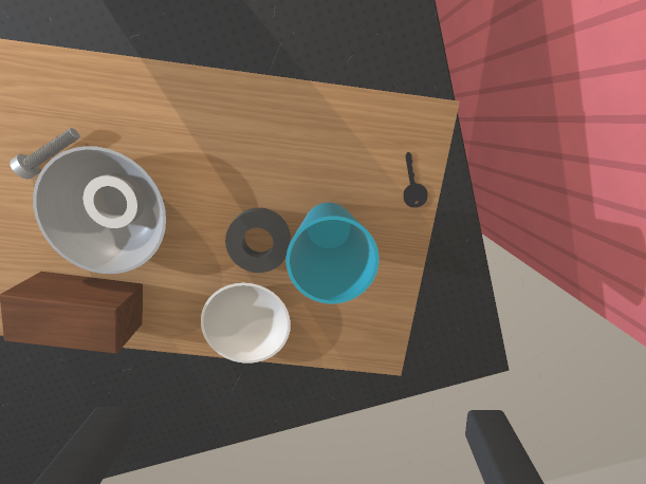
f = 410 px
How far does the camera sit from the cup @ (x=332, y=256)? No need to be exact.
approximately 41 centimeters
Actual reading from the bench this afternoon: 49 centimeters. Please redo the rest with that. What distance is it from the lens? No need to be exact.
49 centimeters
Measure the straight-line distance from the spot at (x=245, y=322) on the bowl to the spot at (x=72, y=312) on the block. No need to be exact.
approximately 20 centimeters
